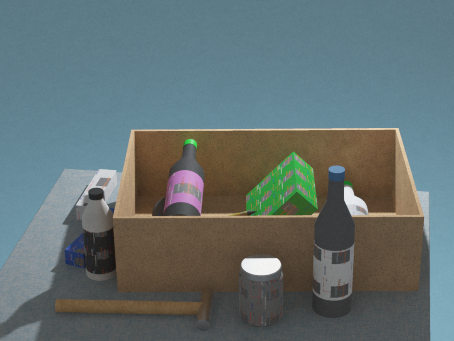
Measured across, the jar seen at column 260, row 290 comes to 8 centimeters.
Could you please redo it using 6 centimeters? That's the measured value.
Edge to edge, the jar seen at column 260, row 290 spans 6 centimeters.
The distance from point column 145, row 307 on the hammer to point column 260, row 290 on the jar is 17 centimeters.
